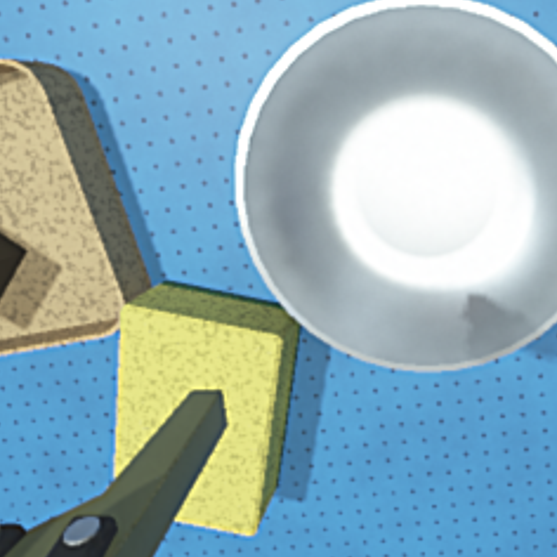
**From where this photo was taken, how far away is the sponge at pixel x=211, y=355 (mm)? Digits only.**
255

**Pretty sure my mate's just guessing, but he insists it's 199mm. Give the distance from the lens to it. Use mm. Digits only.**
255

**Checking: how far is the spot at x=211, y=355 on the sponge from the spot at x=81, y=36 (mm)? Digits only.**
156

